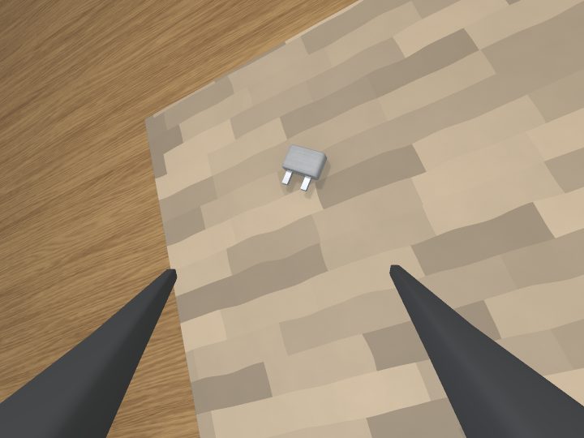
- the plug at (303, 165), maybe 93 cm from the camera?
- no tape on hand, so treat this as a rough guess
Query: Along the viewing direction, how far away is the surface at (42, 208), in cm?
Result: approx. 162.5 cm
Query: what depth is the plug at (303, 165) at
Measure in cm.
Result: approx. 28.8 cm
